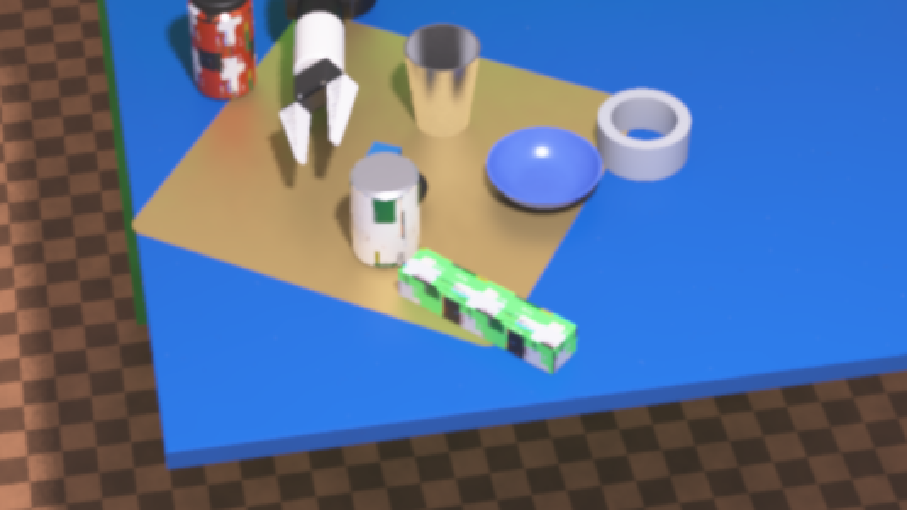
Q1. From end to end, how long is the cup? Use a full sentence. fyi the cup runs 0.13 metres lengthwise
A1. The true length of the cup, not its pixel size, is 0.13 metres.

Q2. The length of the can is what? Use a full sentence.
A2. Along its longest axis, the can measures 0.13 metres.

